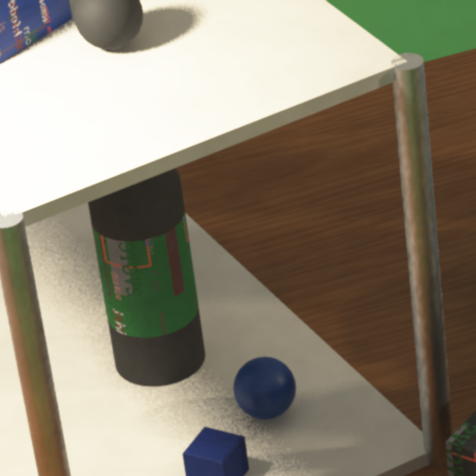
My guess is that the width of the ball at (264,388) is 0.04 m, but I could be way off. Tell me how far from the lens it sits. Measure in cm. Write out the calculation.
Actual size ≈ 3.8 cm
Edges: (234, 388), (295, 388)
Size in pixels = 295 - 234 = 61 px
Focal length ≈ 2710 px
Depth = focal length * actual size / size in pixels = 2710 * 3.8 / 61 = 168.8 cm
